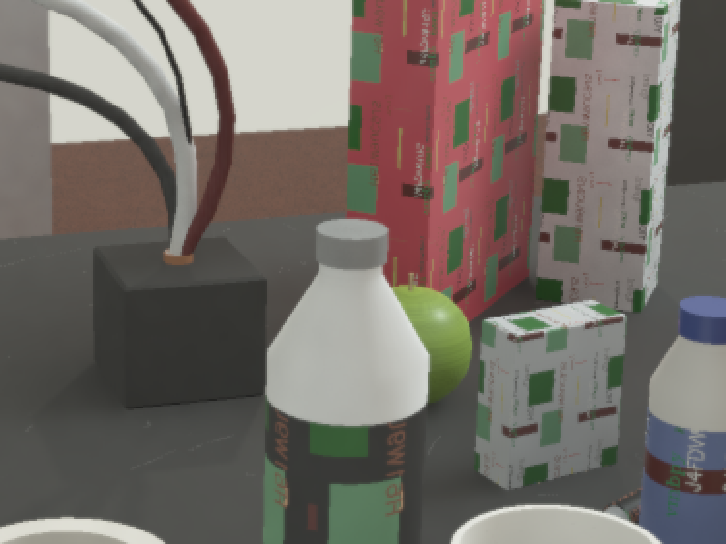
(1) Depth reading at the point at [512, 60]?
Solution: 121.6 centimeters
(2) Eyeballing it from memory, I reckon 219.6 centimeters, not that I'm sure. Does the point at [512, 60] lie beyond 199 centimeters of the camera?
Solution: nope
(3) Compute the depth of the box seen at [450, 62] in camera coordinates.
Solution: 111.7 centimeters
